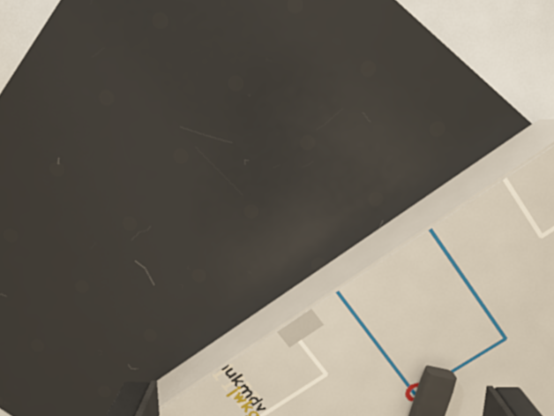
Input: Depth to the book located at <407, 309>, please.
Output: 17.2 cm.
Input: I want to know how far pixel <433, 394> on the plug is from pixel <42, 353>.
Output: 18 cm.
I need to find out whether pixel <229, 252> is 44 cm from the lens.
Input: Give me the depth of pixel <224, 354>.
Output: 18.7 cm.
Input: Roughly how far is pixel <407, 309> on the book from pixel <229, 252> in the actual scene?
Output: 8 cm.
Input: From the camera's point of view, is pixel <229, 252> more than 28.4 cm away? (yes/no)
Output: No.
